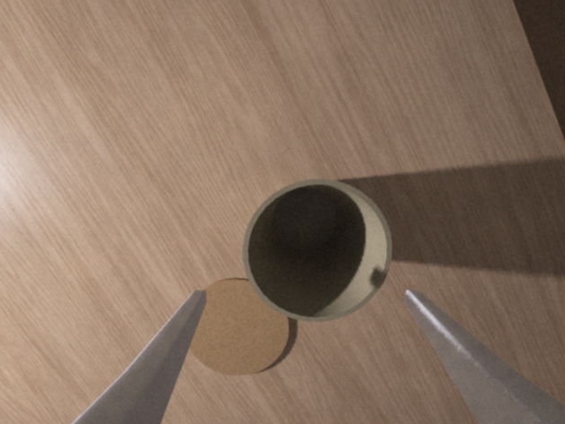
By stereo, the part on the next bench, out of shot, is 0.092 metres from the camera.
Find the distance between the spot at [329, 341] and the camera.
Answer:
0.297 metres.
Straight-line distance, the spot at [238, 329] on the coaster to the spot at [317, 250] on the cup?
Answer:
0.101 metres.
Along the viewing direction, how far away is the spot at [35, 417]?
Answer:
0.309 metres.
